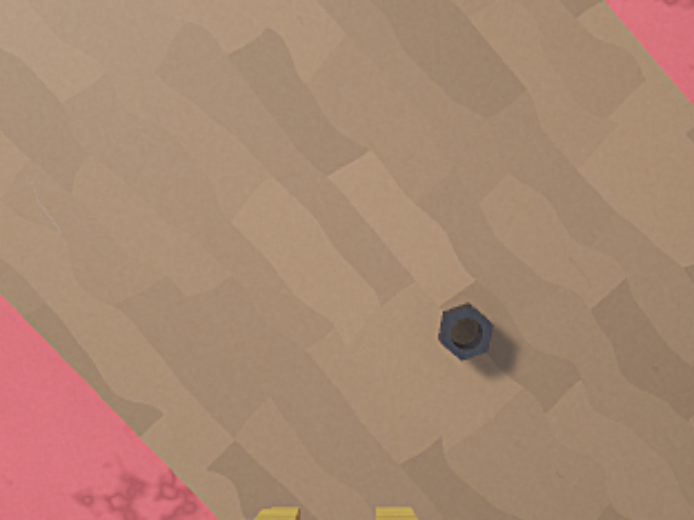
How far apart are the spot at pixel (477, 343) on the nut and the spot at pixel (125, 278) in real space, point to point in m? Approximately 0.119 m.
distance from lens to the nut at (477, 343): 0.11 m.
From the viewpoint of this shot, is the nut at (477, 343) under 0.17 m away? yes
